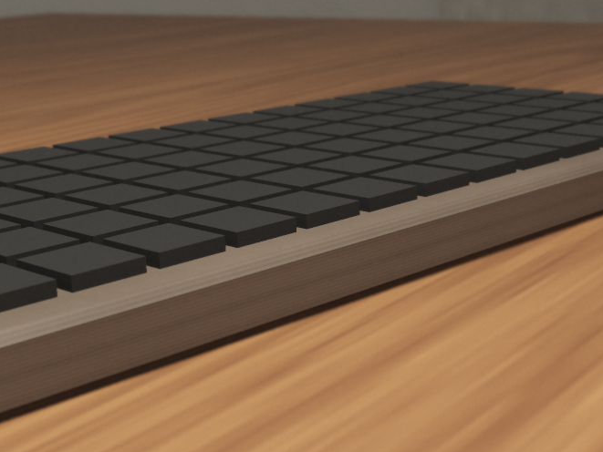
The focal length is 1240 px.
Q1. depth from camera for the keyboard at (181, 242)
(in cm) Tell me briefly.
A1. Somewhere near 22.2 centimetres.

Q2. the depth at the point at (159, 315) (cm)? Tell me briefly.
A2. 20.5 centimetres or so.

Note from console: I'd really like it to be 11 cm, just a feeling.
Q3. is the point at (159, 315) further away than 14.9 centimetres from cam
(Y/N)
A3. Y

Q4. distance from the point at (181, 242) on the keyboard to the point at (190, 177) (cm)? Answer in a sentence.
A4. I get 6.1 centimetres.

